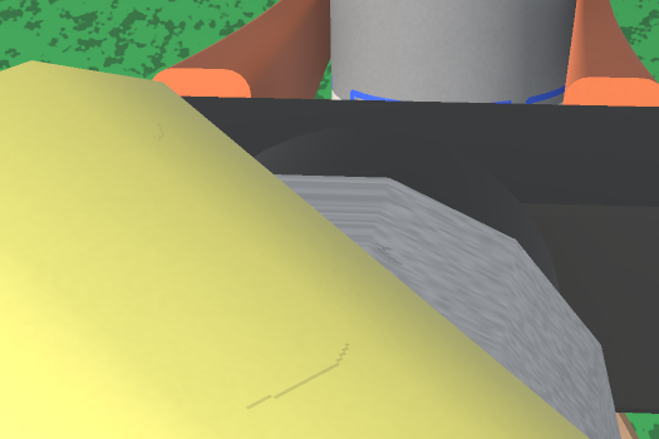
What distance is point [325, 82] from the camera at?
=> 1641mm
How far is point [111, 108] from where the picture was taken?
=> 200mm
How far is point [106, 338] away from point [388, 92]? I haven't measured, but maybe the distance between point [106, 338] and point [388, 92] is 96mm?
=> 260mm
